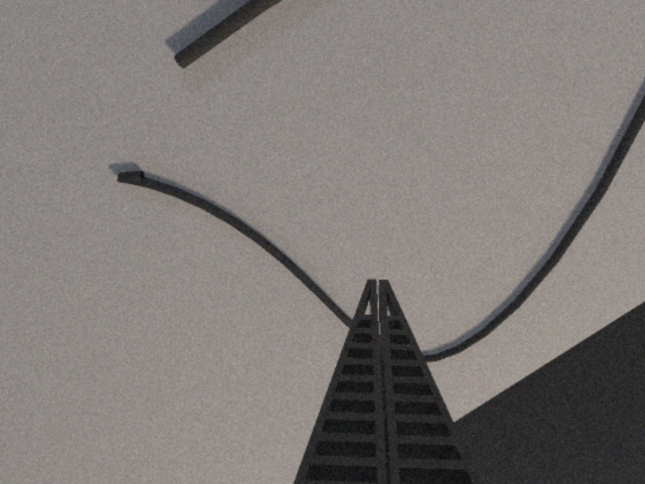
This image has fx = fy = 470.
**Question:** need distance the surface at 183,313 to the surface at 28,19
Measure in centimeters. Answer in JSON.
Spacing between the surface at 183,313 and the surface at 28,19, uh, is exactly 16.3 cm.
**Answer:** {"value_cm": 16.3}

